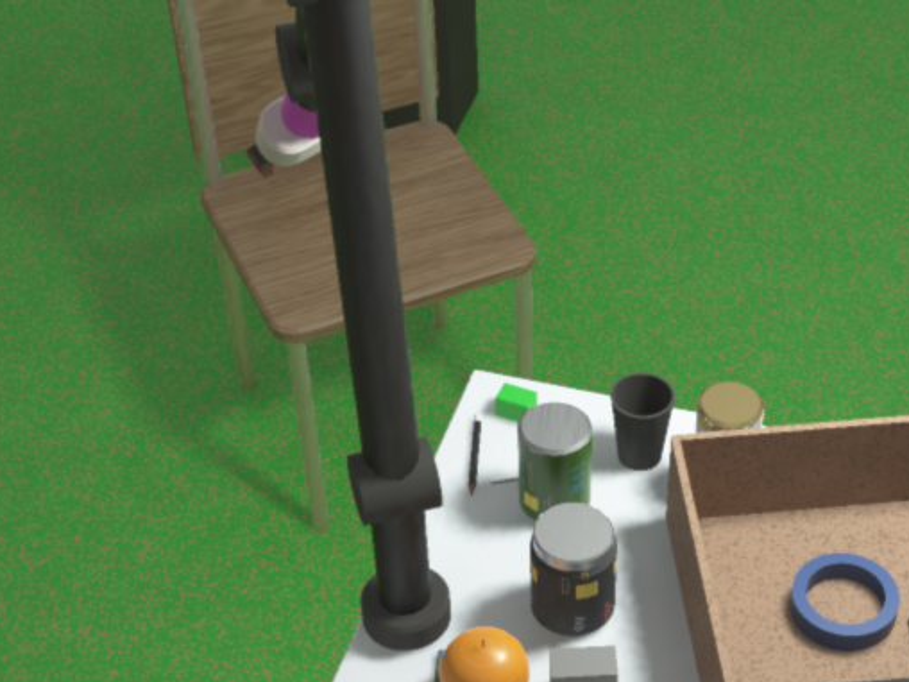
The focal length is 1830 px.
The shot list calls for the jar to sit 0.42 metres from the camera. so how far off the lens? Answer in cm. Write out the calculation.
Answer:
Real size ≈ 7.8 cm
Edge pixels: (530, 569), (614, 569)
Size in pixels = 614 − 530 = 84 px
Distance = focal length × real size / size in pixels = 1830 × 7.8 / 84 = 169.9 cm
